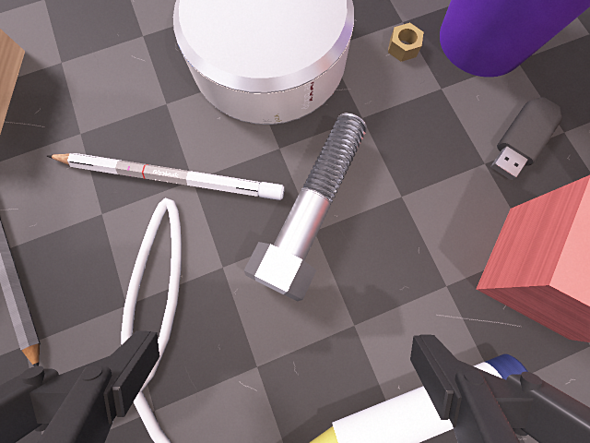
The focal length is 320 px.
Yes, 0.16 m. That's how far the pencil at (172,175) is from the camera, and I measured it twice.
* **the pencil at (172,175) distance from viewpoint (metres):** 0.16
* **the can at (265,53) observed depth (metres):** 0.143
